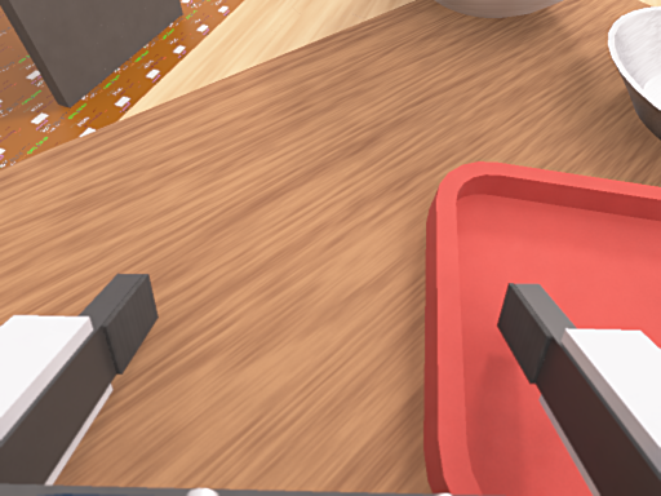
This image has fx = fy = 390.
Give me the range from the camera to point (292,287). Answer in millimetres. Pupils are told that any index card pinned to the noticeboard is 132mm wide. Maybe 136mm.
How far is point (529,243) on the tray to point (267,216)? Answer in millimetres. Close to 100mm.
